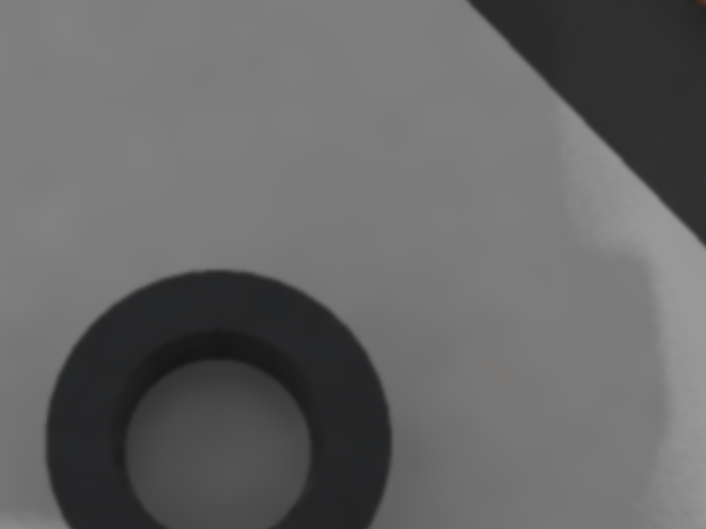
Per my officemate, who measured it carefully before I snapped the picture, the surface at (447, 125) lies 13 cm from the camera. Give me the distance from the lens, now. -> 13 cm
